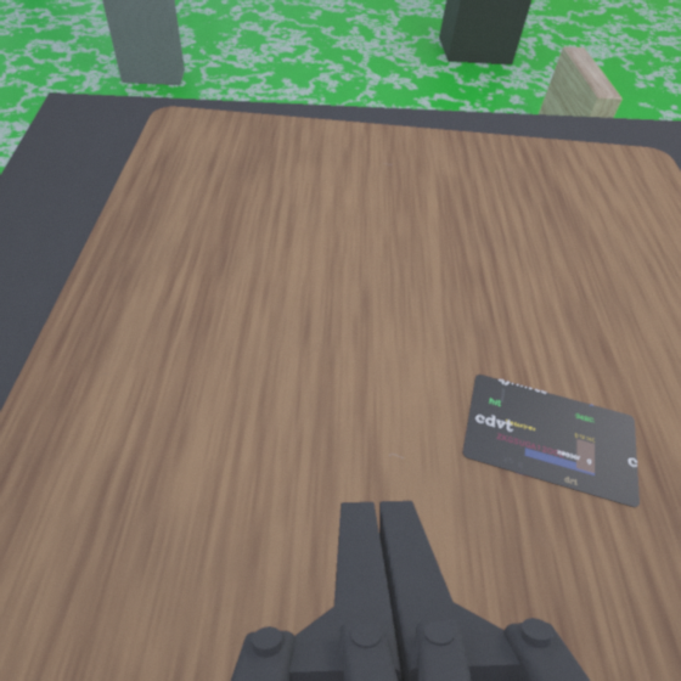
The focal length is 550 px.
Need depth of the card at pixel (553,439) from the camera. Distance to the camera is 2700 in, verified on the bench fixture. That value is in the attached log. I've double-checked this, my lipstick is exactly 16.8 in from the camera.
2700 in can't be right. It looks like about 11.1 in.

